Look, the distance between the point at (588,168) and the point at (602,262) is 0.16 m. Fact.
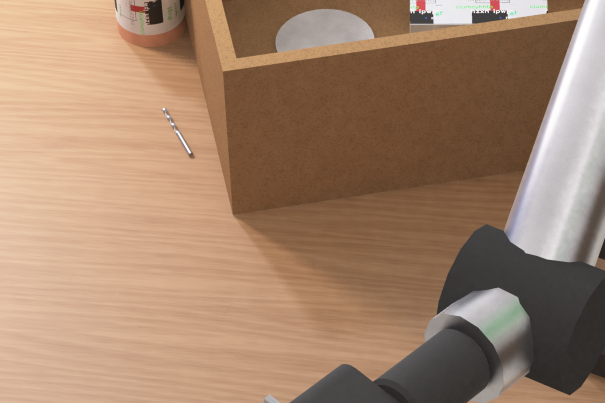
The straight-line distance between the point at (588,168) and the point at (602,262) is 0.16 m.
